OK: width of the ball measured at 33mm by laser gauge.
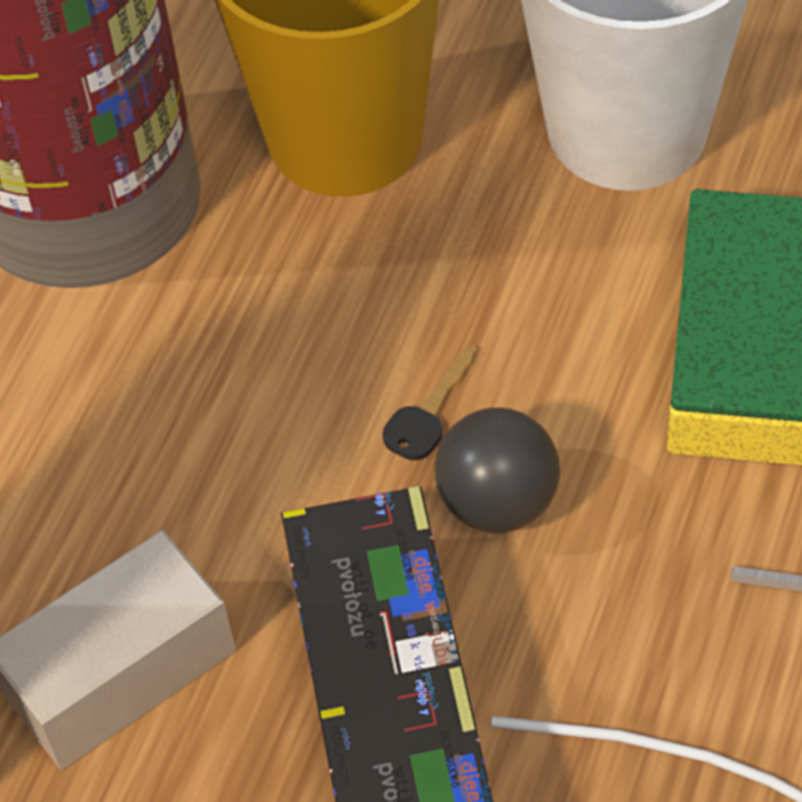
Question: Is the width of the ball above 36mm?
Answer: no

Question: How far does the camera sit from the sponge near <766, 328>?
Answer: approx. 631mm

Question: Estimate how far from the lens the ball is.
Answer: approx. 599mm

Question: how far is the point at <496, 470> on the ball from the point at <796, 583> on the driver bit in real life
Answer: approx. 86mm

